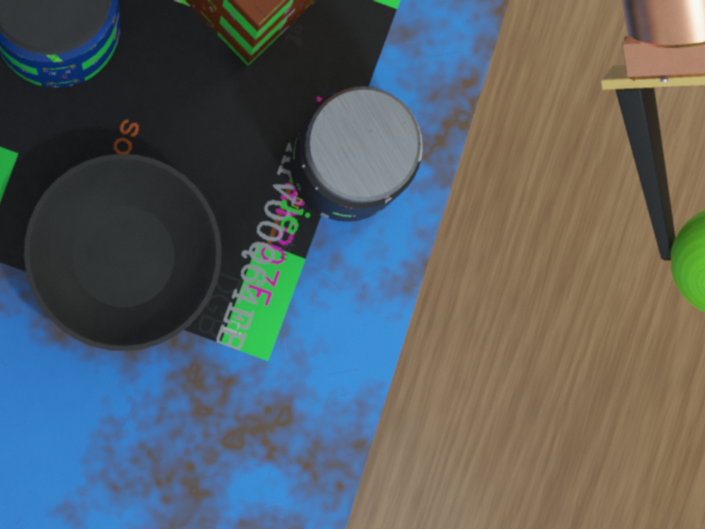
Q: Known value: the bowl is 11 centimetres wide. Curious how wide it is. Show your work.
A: Physical size ~ 11.0 cm (from the question)
So the width is 11.0 cm.
